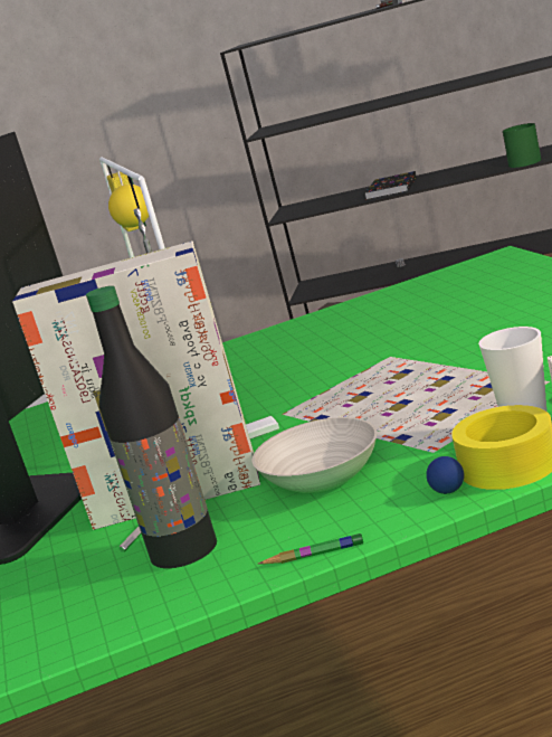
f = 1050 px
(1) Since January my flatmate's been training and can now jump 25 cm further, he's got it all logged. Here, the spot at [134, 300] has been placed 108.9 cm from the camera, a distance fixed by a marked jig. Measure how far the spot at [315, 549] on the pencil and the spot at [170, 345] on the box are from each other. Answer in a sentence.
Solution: It comes to 27.4 cm.
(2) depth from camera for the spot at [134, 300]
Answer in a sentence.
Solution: The stated value is 108.9 cm.
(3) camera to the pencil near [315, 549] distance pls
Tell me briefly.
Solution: 98.1 cm.
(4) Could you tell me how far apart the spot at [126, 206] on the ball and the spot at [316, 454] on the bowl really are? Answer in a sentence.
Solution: It comes to 44 cm.
